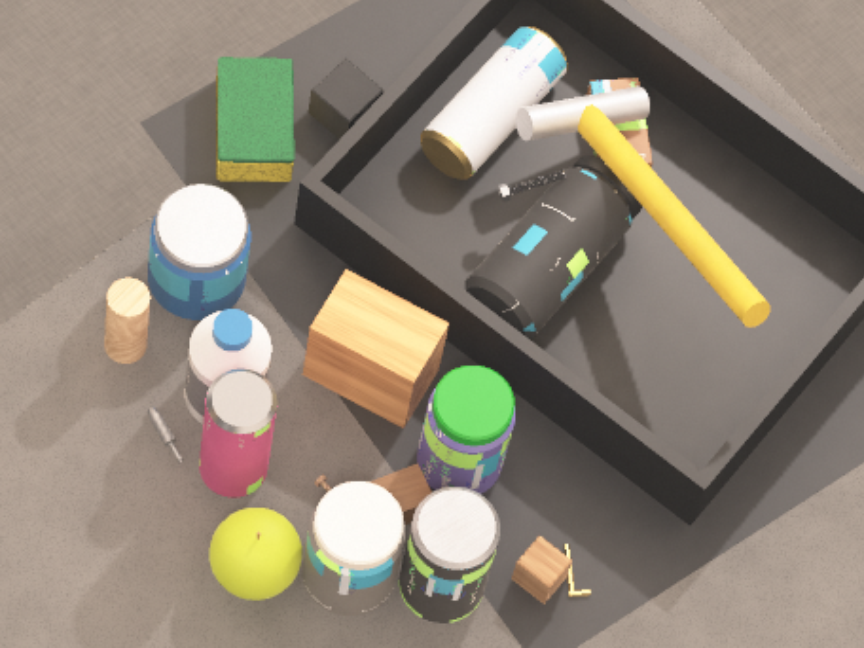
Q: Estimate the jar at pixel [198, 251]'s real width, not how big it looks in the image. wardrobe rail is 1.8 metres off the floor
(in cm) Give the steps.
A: Distance ≈ 312.2 cm
Edge pixels: (150, 252), (249, 252)
Apparent size = 249 − 150 = 99 px
Focal length ≈ 4050 px
Actual size = distance × apparent size ÷ focal length = 312.2 × 99 ÷ 4050 = 7.6 cm
